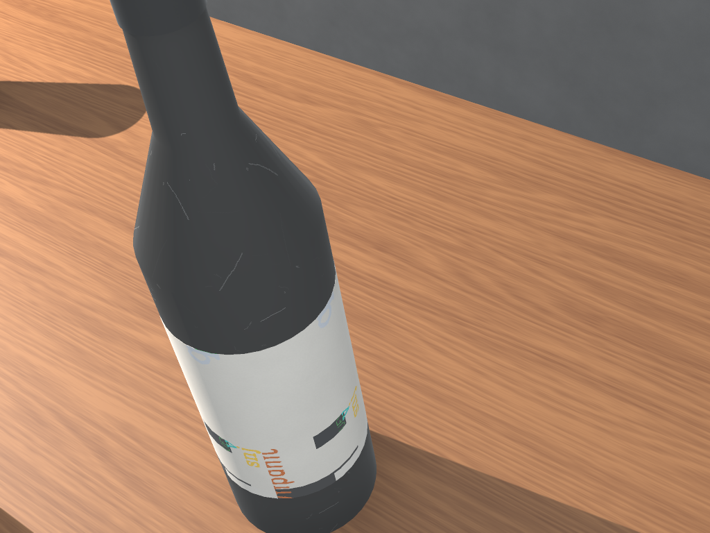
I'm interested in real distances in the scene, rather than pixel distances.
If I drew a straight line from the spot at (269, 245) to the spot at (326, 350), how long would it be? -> around 7.1 centimetres
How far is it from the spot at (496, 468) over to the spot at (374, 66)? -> around 69.3 centimetres
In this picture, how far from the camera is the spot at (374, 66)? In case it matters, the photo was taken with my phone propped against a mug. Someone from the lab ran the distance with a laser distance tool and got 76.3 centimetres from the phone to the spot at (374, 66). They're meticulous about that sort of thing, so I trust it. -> 76.3 centimetres
